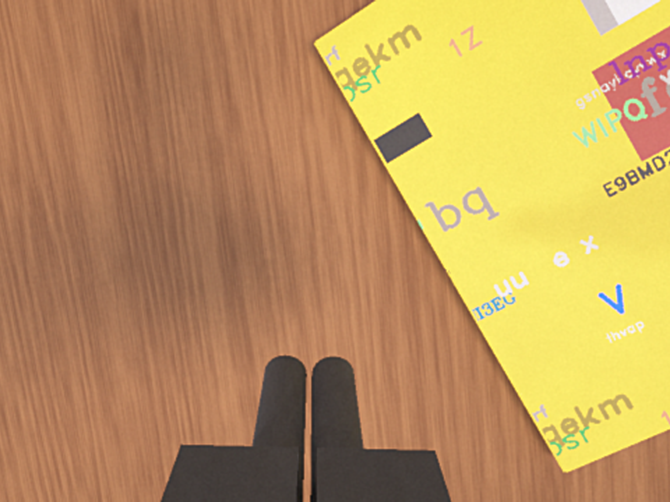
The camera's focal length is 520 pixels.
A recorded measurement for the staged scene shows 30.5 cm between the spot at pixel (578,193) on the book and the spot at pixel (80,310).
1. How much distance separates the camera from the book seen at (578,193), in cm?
27
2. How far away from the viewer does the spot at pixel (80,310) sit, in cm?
33
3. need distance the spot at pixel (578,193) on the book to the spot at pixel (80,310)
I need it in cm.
30.5
